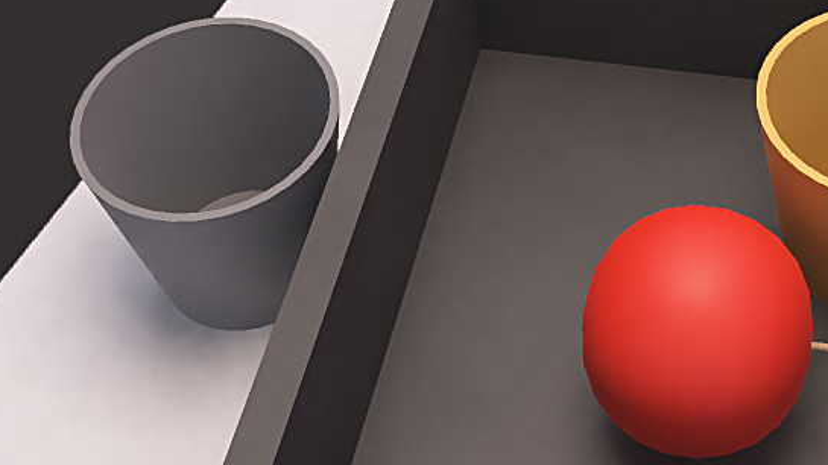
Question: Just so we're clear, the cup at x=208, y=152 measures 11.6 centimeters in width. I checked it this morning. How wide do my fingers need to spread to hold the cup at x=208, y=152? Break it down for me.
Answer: Physical size ≈ 11.6 cm, as given
There's nothing to calculate: the width is 11.6 cm.
